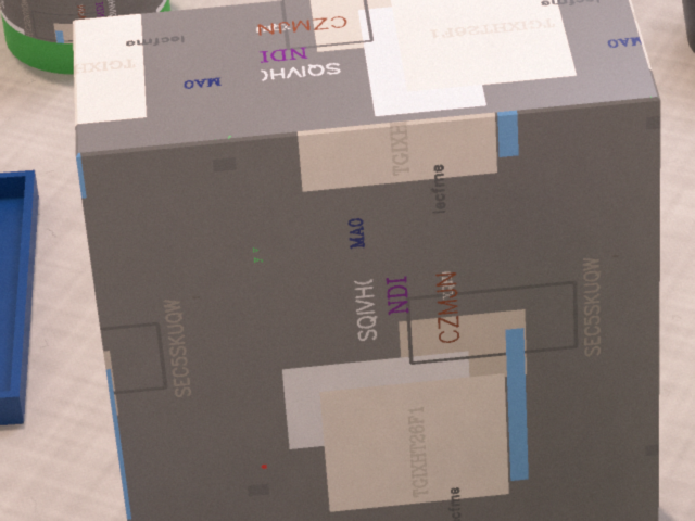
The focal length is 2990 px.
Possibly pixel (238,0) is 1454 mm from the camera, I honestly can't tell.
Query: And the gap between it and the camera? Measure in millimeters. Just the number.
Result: 1231
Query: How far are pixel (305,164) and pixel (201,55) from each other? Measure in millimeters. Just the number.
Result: 51
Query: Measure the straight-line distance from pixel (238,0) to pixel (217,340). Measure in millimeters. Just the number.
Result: 404
